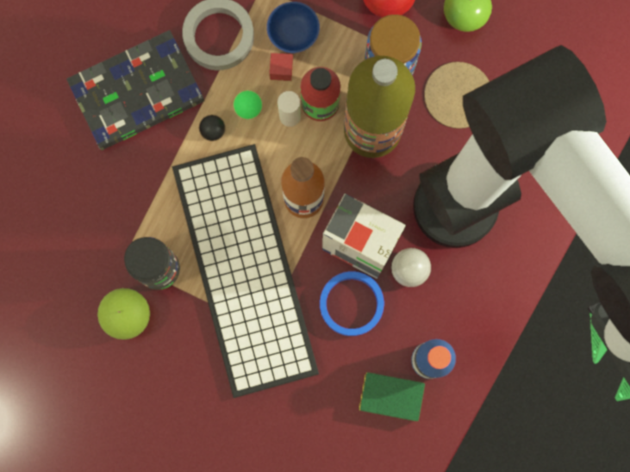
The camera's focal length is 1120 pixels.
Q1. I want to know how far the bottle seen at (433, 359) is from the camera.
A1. Along the camera's viewing axis, the bottle seen at (433, 359) is 1.508 m out.

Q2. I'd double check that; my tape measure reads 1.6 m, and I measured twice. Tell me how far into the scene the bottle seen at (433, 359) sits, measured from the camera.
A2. The distance from the camera to the bottle seen at (433, 359) is 1.6 m.

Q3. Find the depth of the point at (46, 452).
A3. Along the camera's viewing axis, the point at (46, 452) is 1.727 m out.

